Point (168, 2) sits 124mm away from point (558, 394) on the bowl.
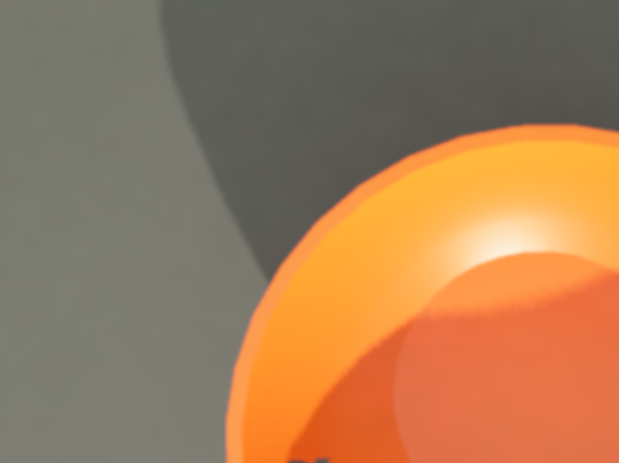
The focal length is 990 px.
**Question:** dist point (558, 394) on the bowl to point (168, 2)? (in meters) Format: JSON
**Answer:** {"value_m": 0.124}

